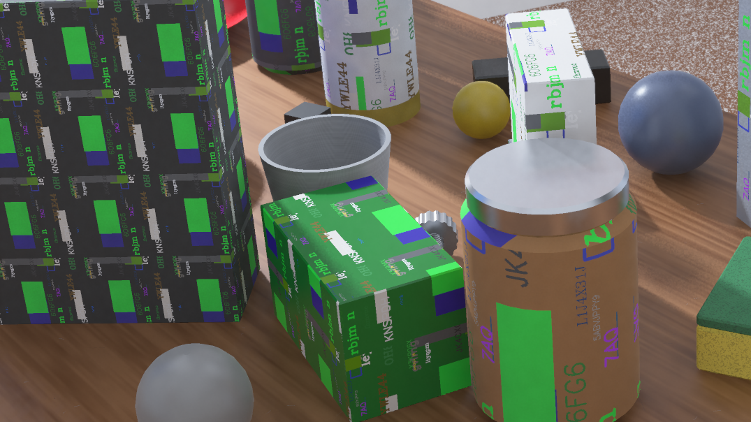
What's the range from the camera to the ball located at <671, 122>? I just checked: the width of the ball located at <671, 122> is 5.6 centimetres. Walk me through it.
True size = 5.6 cm (as stated)
Edges: (618, 122), (723, 122)
Apparent size = 723 − 618 = 105 px
Focal length ≈ 1530 px
Distance = focal length × true size / apparent size = 1530 × 5.6 / 105 = 81.6 cm
